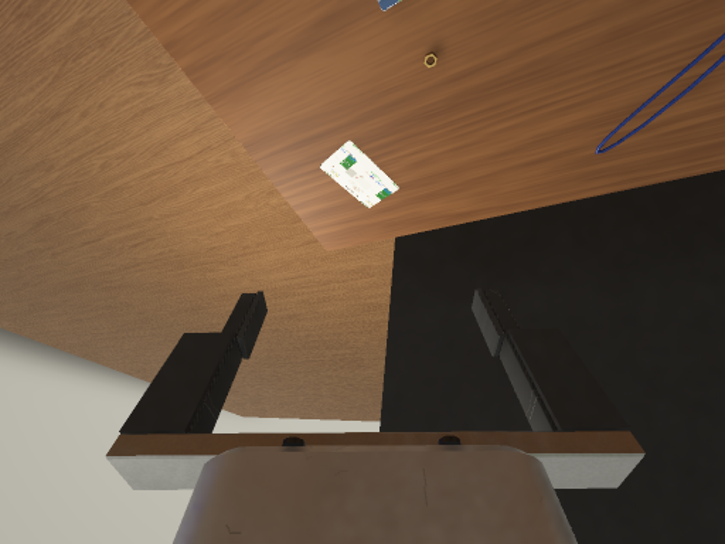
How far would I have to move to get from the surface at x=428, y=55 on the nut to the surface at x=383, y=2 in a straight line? Between the surface at x=428, y=55 on the nut and the surface at x=383, y=2, the distance is 56 millimeters.
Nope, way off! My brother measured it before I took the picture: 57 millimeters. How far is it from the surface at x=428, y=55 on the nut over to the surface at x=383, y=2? Taking depth into account, the surface at x=428, y=55 on the nut and the surface at x=383, y=2 are 57 millimeters apart.
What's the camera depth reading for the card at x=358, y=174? The depth at the card at x=358, y=174 is 402 millimeters.
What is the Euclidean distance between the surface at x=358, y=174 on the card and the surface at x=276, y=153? The distance from the surface at x=358, y=174 on the card to the surface at x=276, y=153 is 102 millimeters.
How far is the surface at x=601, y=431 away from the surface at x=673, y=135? A string stretched from the surface at x=601, y=431 to the surface at x=673, y=135 would measure 386 millimeters.
